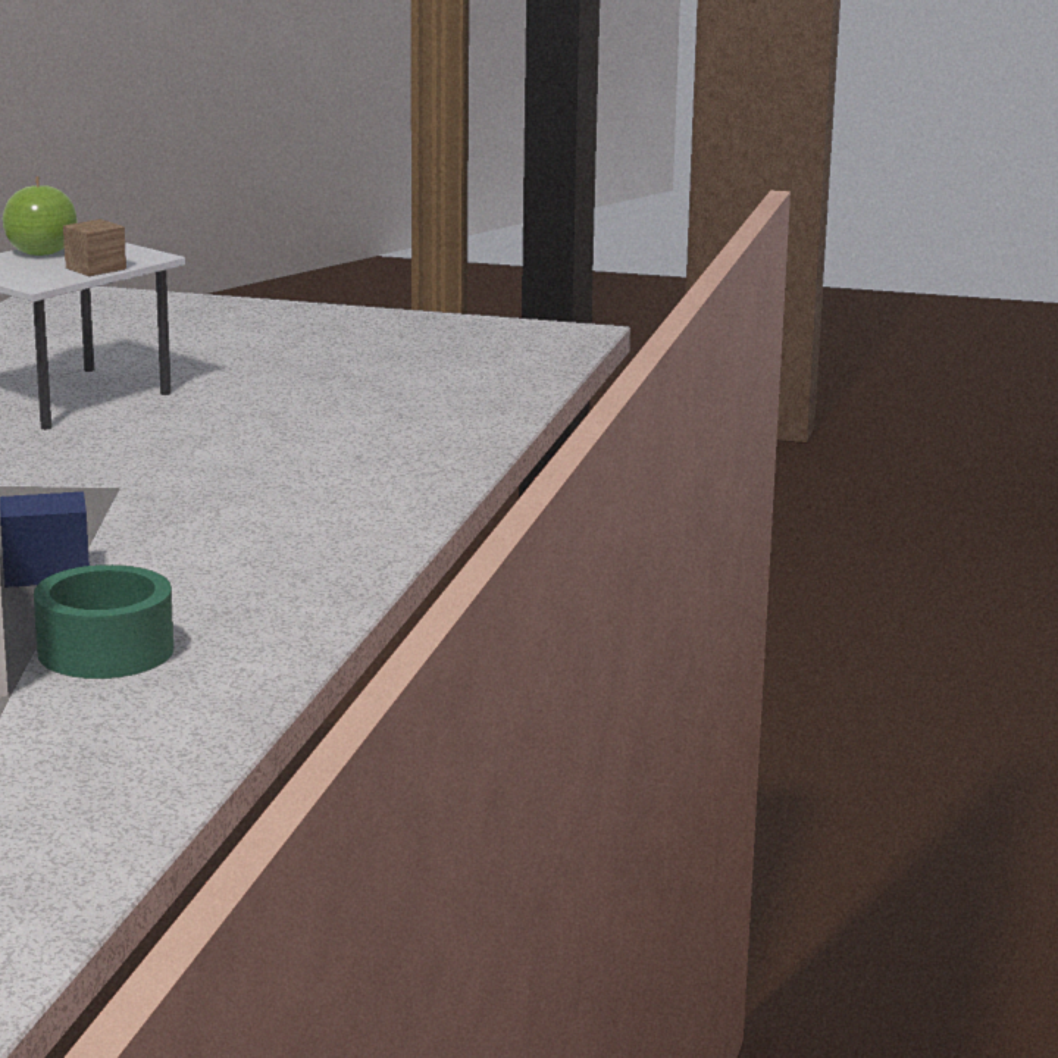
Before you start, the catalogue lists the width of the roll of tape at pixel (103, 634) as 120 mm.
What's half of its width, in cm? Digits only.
6
